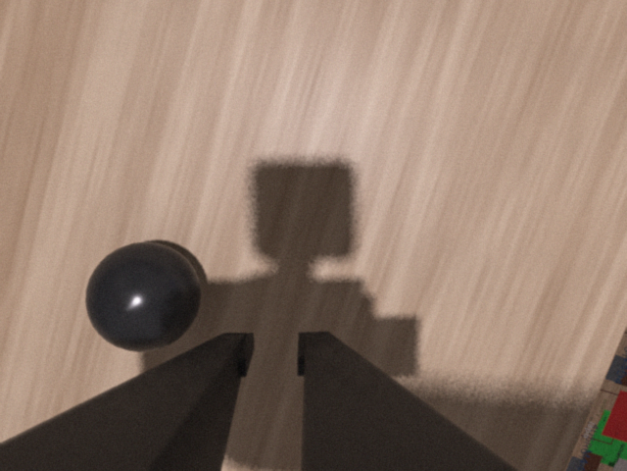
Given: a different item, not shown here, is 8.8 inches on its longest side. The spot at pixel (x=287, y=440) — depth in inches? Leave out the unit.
8.1
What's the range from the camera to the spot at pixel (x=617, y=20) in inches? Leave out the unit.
7.1
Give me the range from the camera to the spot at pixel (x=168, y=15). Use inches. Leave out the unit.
7.1
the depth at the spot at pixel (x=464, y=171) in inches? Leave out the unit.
7.4
